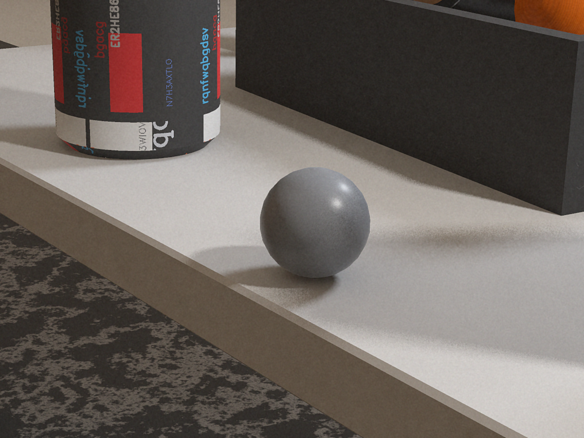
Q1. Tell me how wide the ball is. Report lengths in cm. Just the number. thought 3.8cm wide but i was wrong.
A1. 3.9

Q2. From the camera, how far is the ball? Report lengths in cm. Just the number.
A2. 39.2

